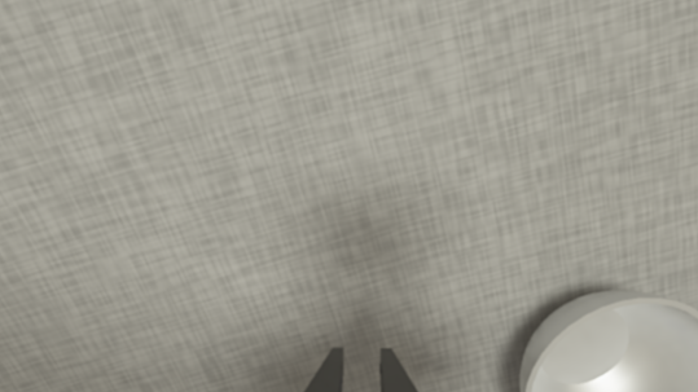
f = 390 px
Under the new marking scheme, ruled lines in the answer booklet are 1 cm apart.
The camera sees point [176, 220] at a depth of 20.1 cm.
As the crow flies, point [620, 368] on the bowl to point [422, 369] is 11.9 cm.
